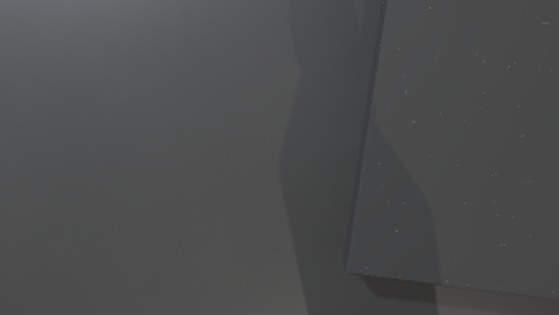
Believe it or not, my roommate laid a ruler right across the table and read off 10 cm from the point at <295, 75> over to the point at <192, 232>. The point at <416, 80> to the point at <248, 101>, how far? 8.7 cm
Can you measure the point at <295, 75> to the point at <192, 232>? No need to estimate: it's 10 cm.
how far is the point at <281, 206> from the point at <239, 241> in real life It comes to 2.9 cm.
